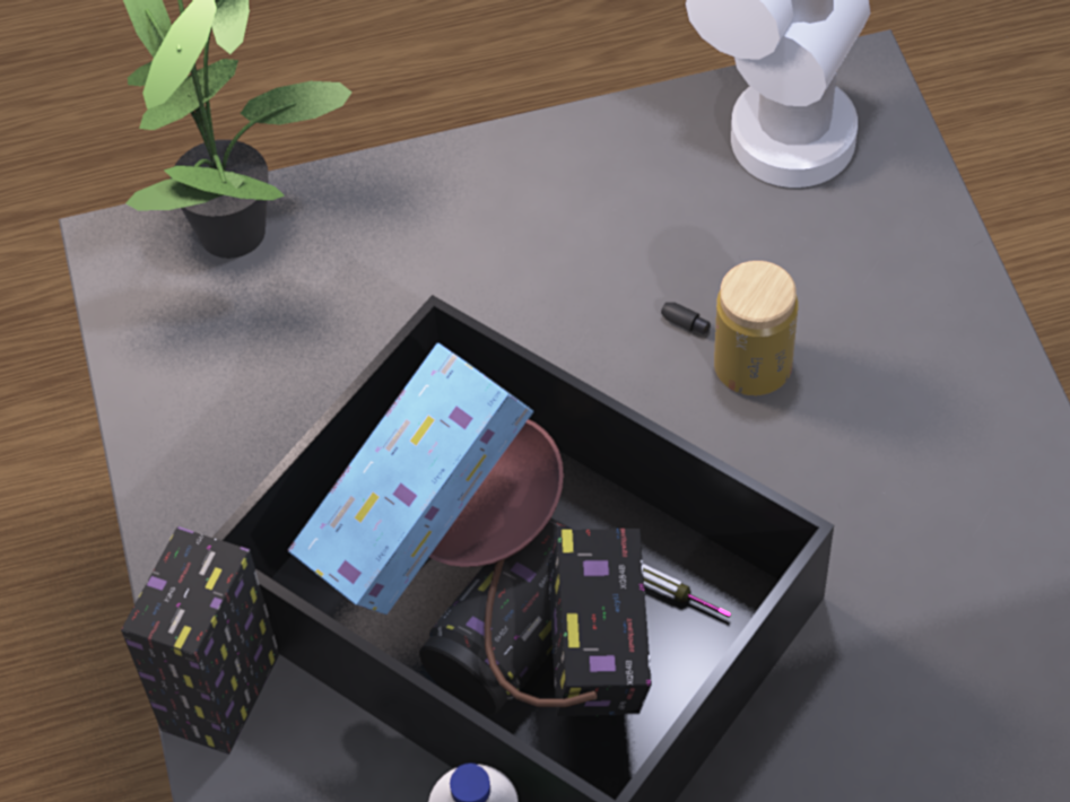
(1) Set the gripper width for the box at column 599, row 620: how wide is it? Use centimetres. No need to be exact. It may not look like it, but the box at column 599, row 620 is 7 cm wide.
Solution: 7 cm.
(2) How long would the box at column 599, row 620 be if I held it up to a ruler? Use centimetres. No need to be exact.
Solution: 14 cm.
